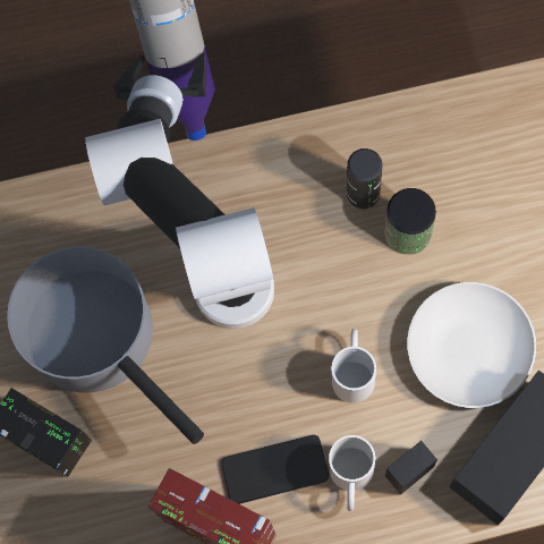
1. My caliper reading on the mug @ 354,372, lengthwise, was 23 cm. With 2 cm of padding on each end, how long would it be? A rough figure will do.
27 cm.
